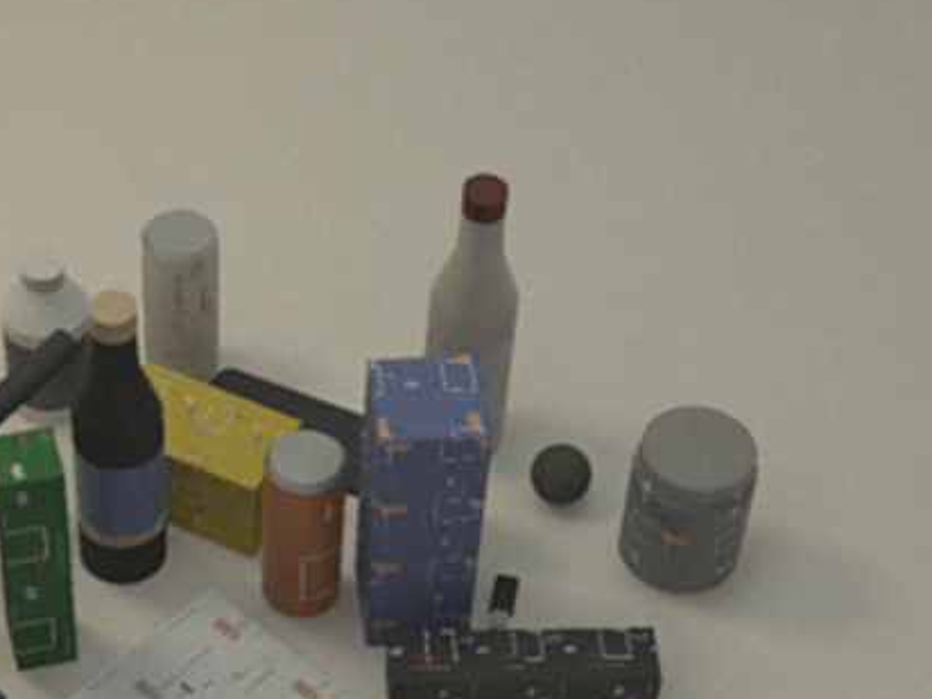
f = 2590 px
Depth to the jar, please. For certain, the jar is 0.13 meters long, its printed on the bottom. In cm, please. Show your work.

True size = 13.0 cm (given)
Edges: (670, 592), (707, 408)
Size in pixels = sqrt((707 - 670)**2 + (592 - 408)**2) = 188 px
Distance = focal length * true size / size in pixels = 2590 * 13.0 / 188 = 179.1 cm
